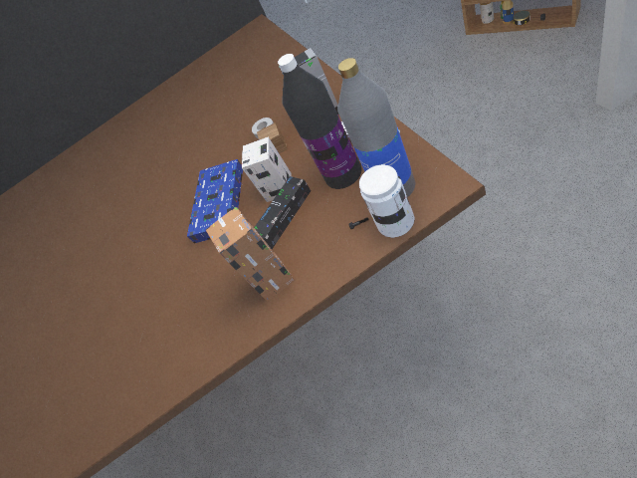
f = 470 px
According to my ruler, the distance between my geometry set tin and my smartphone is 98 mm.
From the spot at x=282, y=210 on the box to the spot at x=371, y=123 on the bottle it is 306 mm.
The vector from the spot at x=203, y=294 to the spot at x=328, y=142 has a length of 422 mm.
